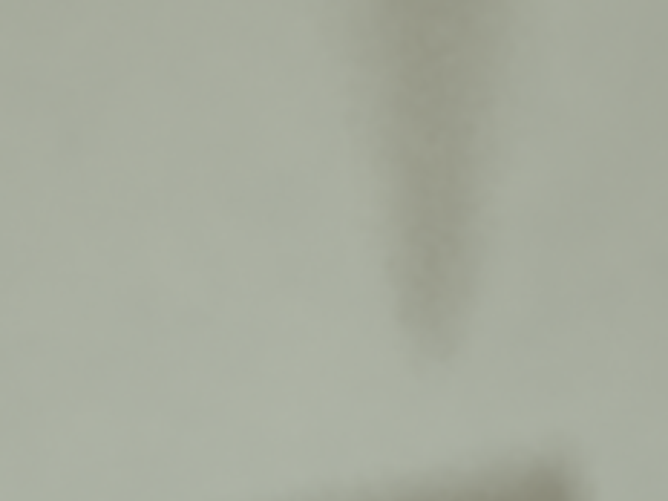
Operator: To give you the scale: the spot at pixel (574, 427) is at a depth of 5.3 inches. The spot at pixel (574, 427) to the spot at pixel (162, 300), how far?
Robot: 2 inches
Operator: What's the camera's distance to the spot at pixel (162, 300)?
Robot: 5.1 inches
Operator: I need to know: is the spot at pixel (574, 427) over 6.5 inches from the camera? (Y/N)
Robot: N
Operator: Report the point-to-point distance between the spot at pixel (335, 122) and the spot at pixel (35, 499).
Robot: 2.2 inches
